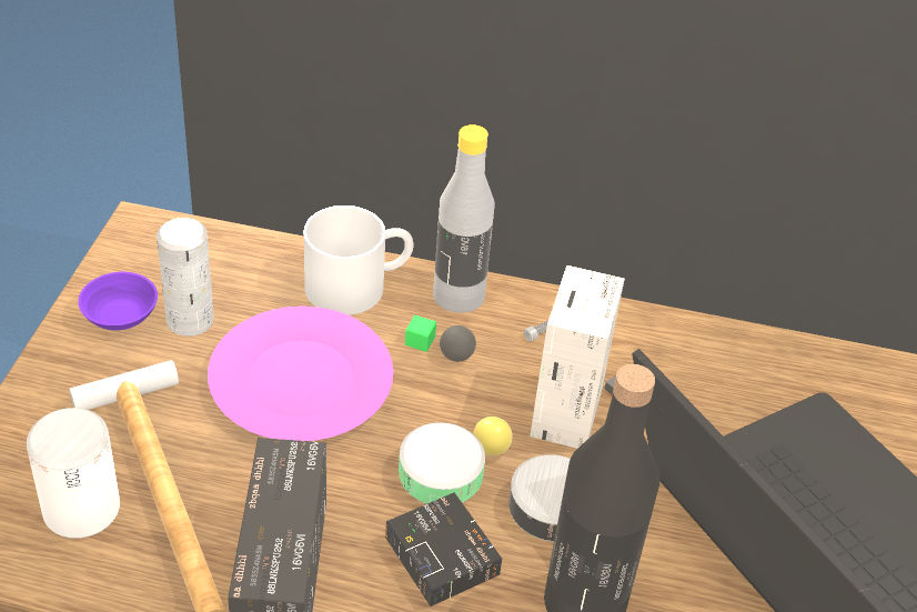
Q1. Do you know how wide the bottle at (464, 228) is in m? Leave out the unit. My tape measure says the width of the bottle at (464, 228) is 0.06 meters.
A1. 0.06

